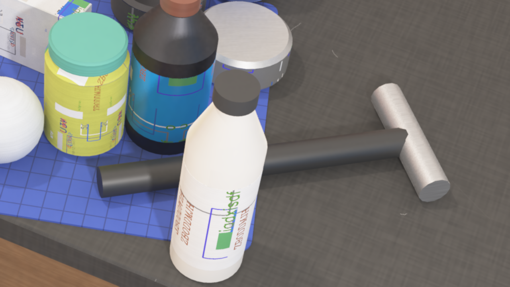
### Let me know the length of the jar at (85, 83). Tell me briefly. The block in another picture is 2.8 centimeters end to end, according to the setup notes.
11.4 centimeters, roughly.

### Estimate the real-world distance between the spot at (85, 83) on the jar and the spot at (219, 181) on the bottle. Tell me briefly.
Close to 14.9 centimeters.

